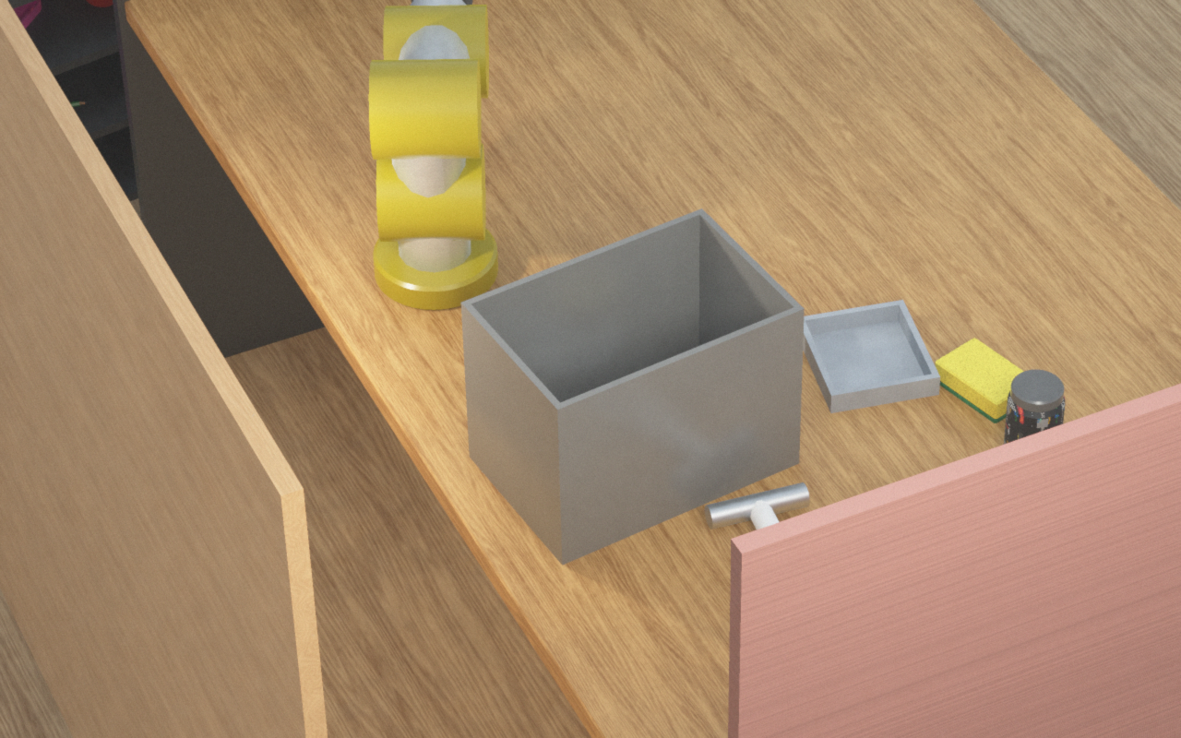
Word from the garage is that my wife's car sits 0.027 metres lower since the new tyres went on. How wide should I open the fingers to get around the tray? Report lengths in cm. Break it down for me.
Distance from the camera ≈ 379.9 cm
Edge pixels: (810, 366), (925, 346)
Size in pixels = sqrt((925 - 810)^2 + (366 - 346)^2) = 117 px
Focal length ≈ 3400 px
True size = distance from the camera * size in pixels / focal length = 379.9 * 117 / 3400 = 13.1 cm
